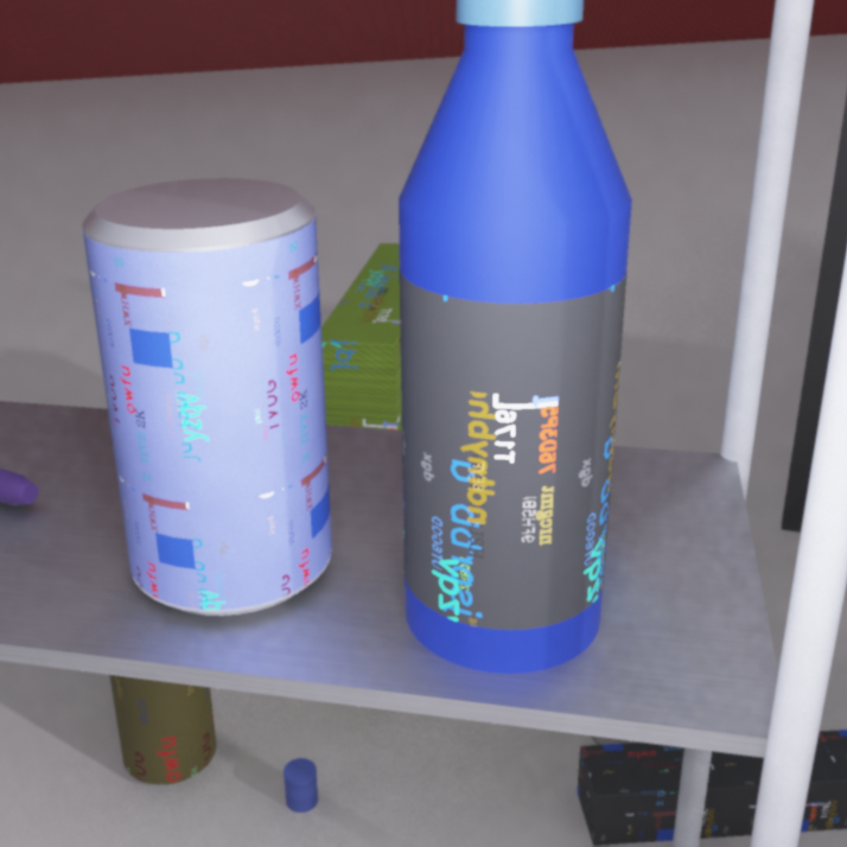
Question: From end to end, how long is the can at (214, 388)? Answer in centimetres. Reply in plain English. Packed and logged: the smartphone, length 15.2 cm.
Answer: Roughly 13.1 cm.

